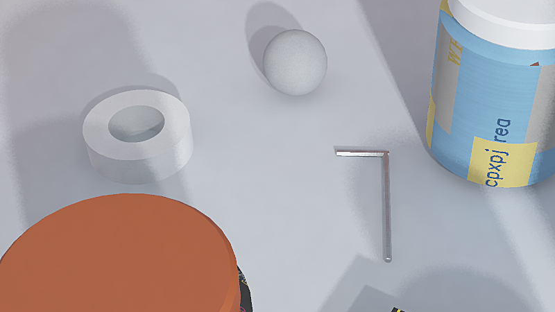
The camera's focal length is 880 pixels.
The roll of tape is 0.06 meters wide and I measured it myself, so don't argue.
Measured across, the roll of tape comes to 0.06 meters.
